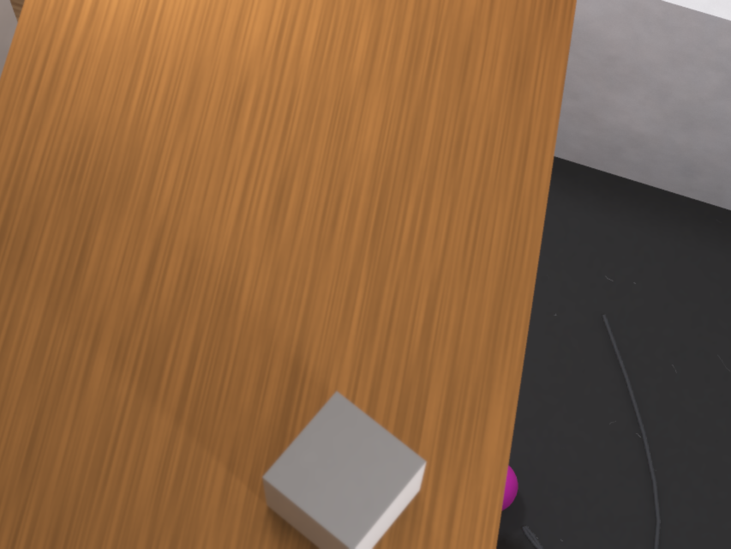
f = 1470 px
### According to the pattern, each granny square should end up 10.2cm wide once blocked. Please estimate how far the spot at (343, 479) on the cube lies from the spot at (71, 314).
Straight line: 10.8cm.

